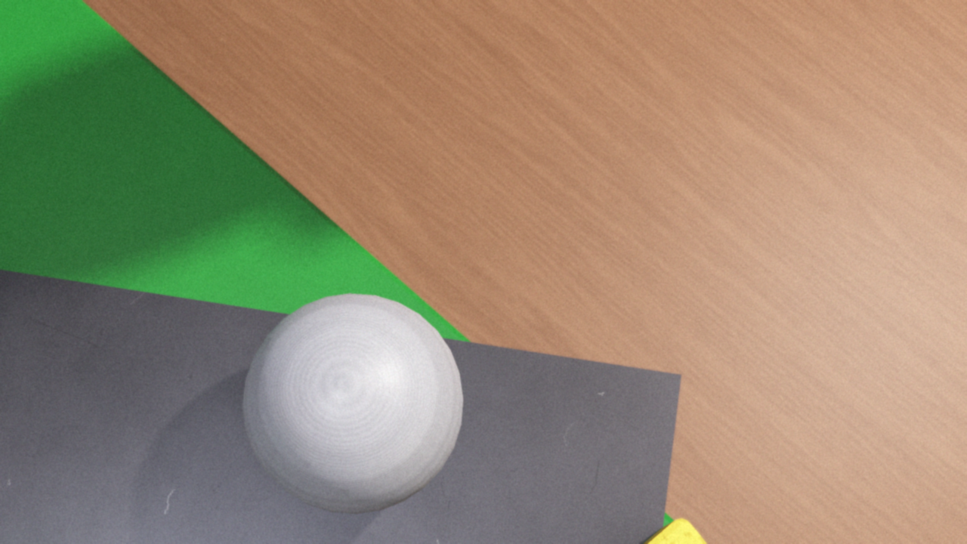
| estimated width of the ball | 6 cm |
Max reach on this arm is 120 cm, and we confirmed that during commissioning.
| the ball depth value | 39 cm |
